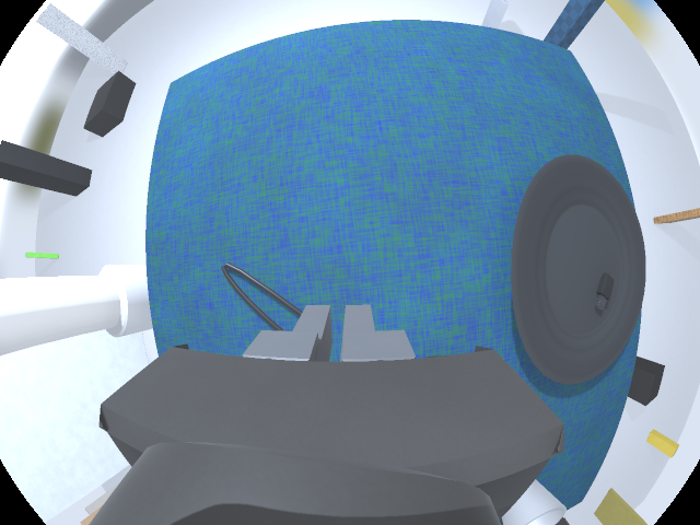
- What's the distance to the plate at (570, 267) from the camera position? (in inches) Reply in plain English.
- Looks like 6.5 inches.
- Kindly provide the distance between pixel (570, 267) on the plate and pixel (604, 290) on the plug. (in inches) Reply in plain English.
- Approximately 2.1 inches.
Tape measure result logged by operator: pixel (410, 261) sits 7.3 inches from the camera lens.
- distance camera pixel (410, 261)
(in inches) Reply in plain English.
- The depth is 7.3 inches.
